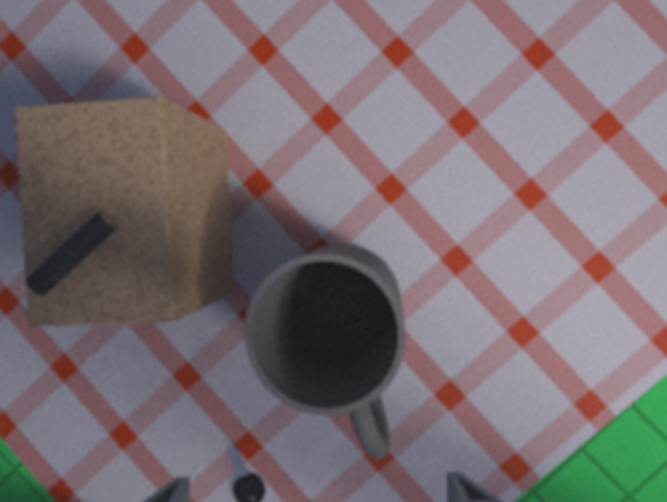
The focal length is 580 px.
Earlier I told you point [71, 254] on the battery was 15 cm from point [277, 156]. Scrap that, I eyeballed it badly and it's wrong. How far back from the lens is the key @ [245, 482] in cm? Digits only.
35
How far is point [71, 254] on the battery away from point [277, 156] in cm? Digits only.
13.8
